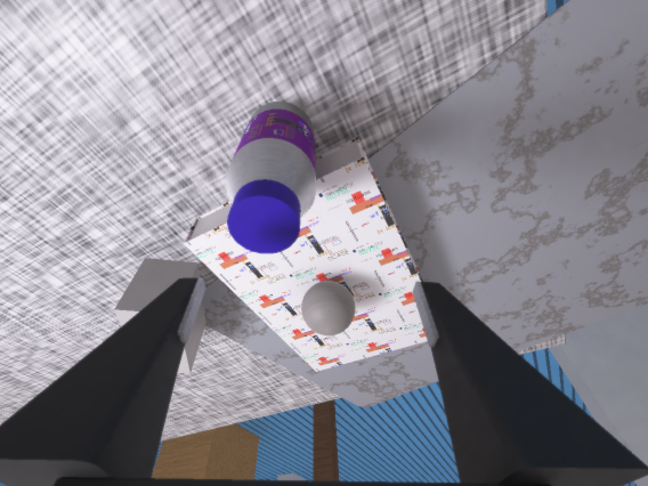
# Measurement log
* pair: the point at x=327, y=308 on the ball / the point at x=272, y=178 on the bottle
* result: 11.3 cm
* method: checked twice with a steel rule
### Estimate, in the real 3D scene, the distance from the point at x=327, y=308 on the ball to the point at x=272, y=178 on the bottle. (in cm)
It comes to 11.3 cm.

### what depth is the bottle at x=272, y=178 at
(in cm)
Depth: 13.3 cm.

